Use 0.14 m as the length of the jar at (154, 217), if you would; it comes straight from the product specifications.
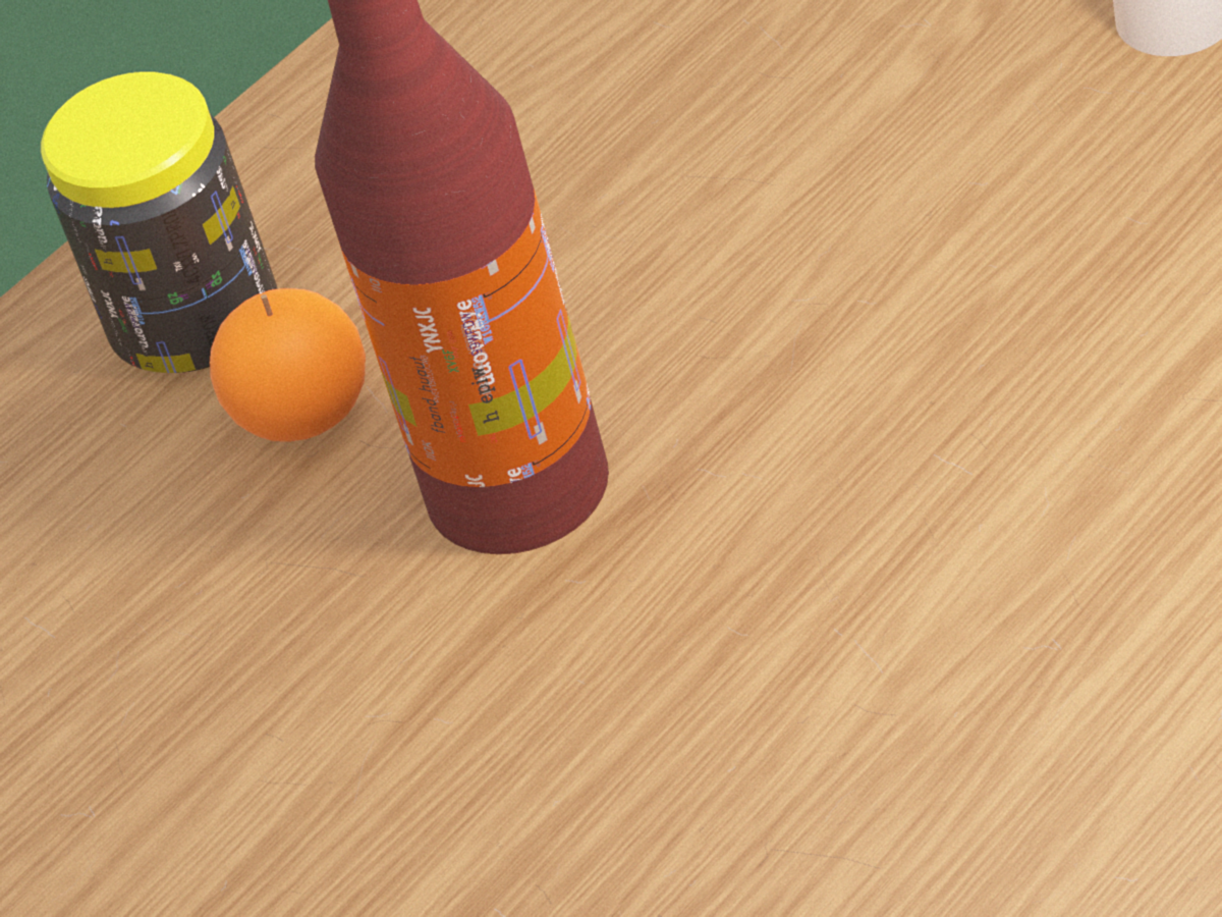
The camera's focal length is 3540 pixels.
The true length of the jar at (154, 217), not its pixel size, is 0.14 m.
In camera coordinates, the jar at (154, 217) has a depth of 1.67 m.
